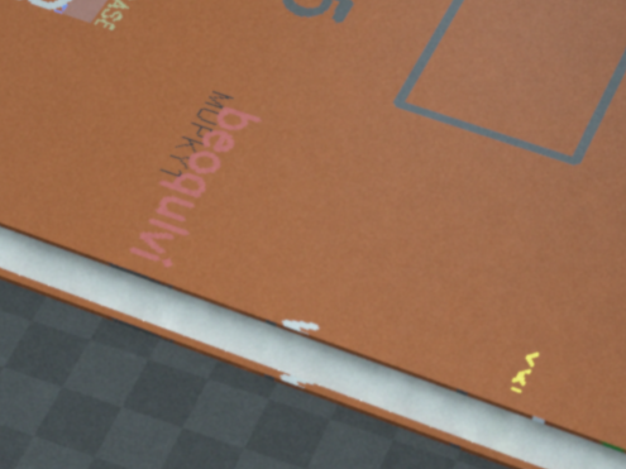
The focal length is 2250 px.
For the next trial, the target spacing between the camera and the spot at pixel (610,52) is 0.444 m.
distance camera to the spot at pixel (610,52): 0.378 m
